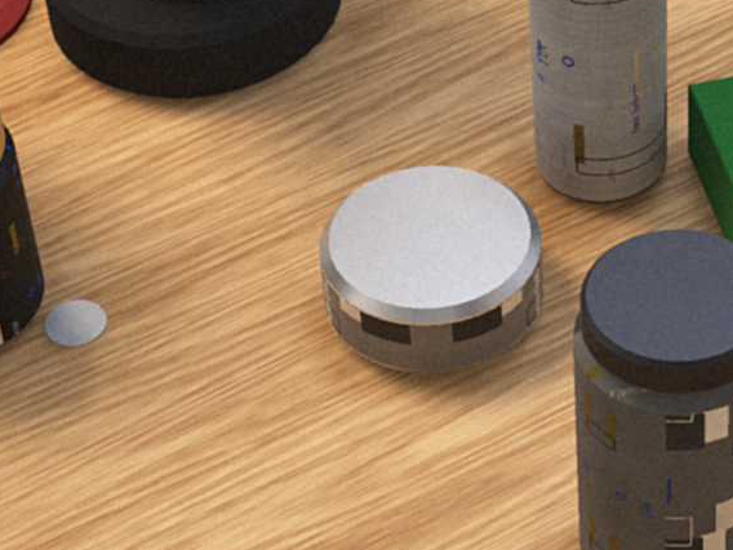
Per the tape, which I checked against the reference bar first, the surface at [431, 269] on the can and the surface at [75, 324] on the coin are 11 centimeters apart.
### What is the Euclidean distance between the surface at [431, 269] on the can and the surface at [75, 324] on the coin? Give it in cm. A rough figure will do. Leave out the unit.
11

